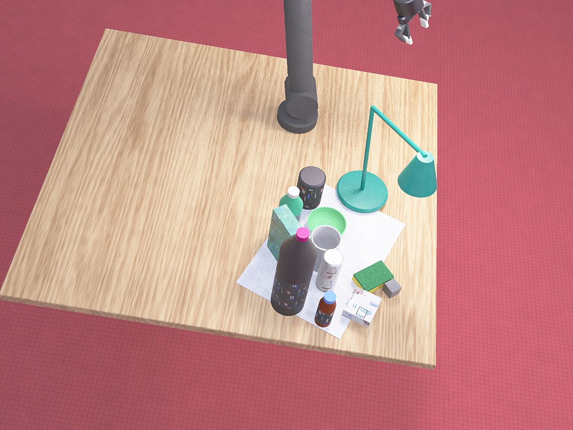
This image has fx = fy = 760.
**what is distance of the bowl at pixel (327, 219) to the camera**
2.09 metres

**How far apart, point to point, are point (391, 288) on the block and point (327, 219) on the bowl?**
0.28 metres

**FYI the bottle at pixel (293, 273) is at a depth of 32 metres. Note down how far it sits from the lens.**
It looks closer to 1.74 metres, so I'd double-check that 32 metres.

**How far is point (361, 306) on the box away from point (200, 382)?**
0.76 metres

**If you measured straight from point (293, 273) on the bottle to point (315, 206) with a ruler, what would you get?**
0.4 metres

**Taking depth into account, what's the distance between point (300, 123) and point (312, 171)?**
0.26 metres

